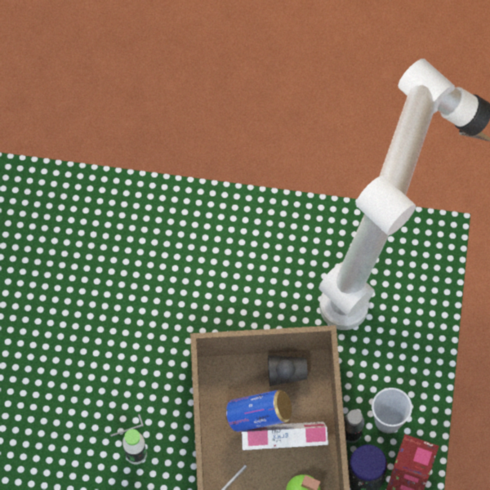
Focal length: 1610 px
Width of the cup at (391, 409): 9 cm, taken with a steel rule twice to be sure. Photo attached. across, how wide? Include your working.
True span = 9.0 cm (as stated)
Answer: 9.0 cm
